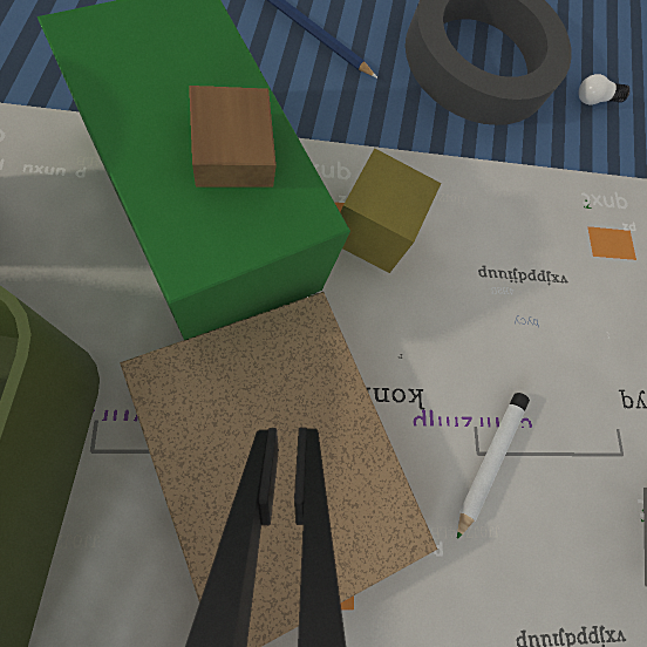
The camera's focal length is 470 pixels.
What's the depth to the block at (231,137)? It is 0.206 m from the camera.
0.206 m
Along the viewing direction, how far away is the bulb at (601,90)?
0.373 m
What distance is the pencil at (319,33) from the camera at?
0.355 m
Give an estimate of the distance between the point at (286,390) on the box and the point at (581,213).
0.267 m
